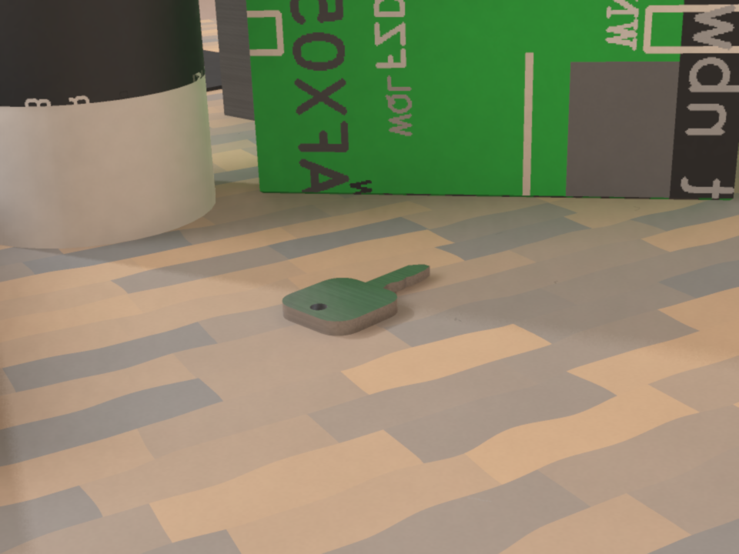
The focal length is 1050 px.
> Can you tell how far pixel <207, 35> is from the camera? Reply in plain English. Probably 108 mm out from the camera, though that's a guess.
Along the camera's viewing axis, pixel <207, 35> is 678 mm out.
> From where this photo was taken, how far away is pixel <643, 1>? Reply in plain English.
Relative to the camera, pixel <643, 1> sits at a depth of 297 mm.
